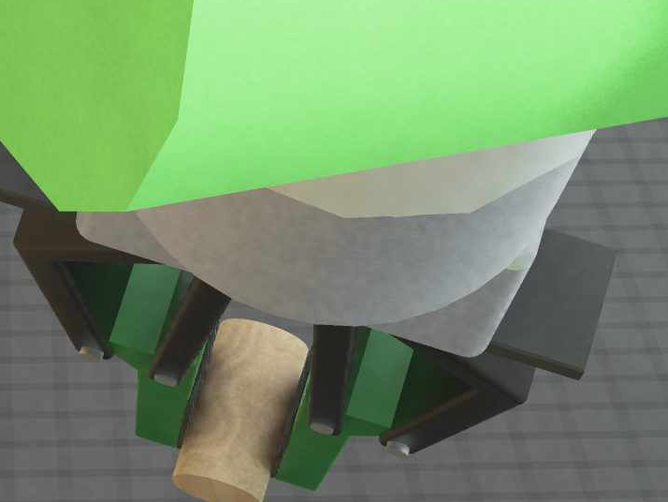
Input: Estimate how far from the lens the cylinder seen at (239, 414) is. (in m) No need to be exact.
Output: 0.69
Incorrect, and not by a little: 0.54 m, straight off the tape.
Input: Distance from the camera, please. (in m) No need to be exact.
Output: 0.54
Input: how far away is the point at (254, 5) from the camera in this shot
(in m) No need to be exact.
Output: 0.27
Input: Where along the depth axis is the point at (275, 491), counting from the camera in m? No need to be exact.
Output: 0.75
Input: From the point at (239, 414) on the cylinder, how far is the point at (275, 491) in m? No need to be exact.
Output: 0.21
